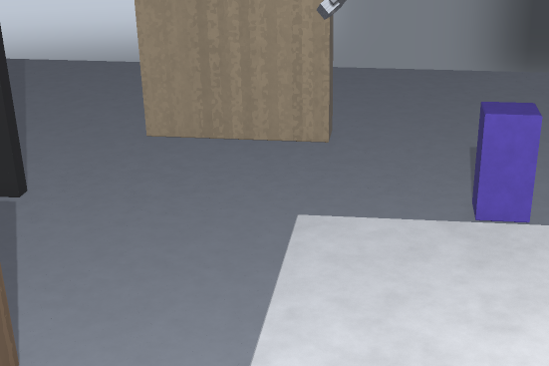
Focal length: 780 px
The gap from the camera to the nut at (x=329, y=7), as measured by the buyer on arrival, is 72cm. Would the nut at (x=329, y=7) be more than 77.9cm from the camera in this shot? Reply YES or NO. NO
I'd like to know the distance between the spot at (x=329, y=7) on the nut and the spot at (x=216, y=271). Approximately 159.5cm
